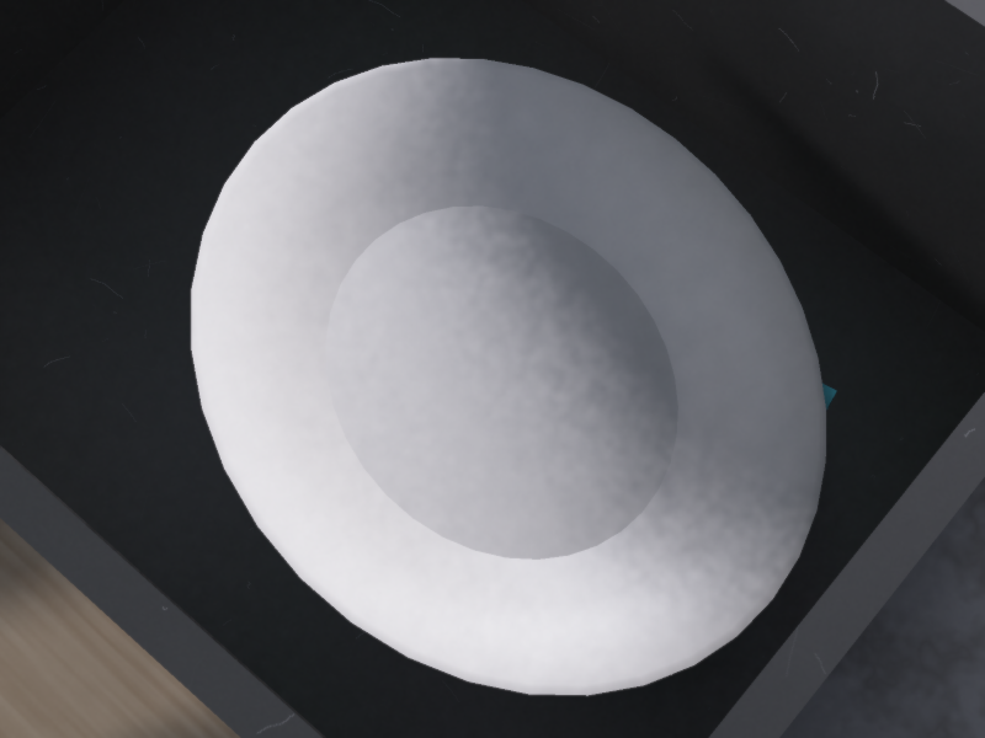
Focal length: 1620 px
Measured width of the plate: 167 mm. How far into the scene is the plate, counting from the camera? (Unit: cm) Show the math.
True size: about 16.7 cm, as given
Endpoints: (264, 132), (752, 619)
Apparent size = sqrt((752 - 264)^2 + (619 - 132)^2) = 689 px
Depth = focal length * true size / apparent size = 1620 * 16.7 / 689 = 39.3 cm
